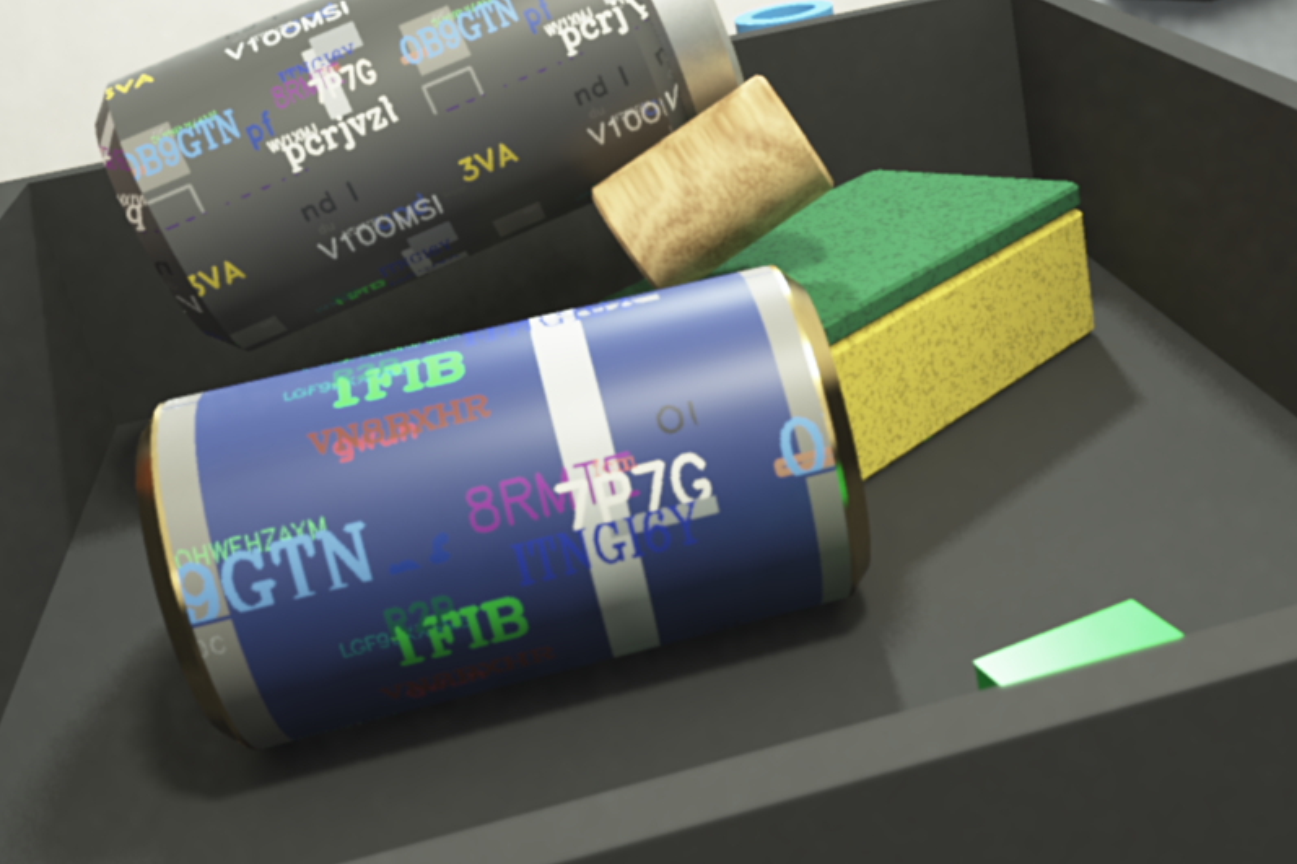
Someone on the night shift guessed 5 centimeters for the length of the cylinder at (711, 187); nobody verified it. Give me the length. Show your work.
Distance from the camera ≈ 40.4 cm
Opposite edges: (625, 248), (798, 129)
Apparent span = √((798 − 625)² + (248 − 129)²) = 210 px
Focal length ≈ 1840 px
Real span = distance from the camera × apparent span / focal length = 40.4 × 210 / 1840 = 4.6 cm
